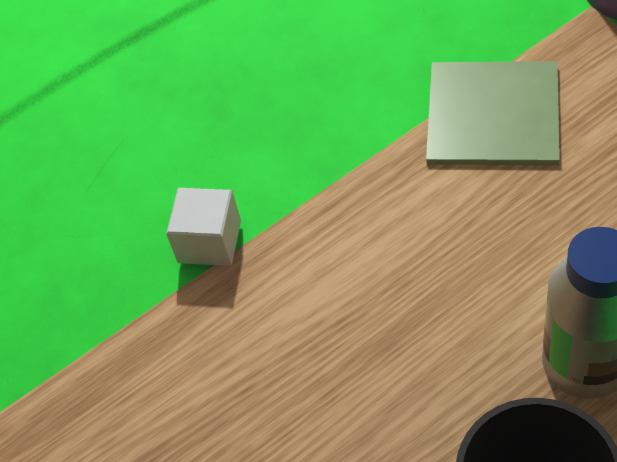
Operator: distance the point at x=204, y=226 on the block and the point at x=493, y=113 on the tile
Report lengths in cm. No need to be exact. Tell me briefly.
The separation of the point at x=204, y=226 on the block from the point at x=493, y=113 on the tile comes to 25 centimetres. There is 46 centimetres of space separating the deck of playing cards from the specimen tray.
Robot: That's given as 25 centimetres.
